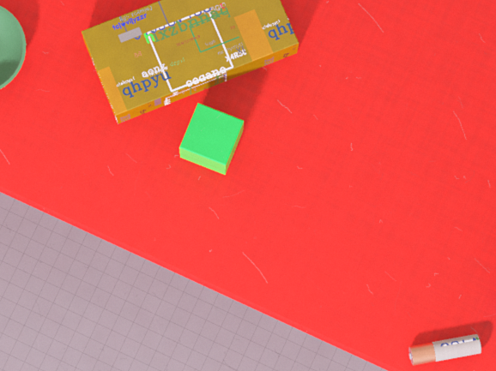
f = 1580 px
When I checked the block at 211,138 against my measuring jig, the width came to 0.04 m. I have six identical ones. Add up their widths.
0.24 m.
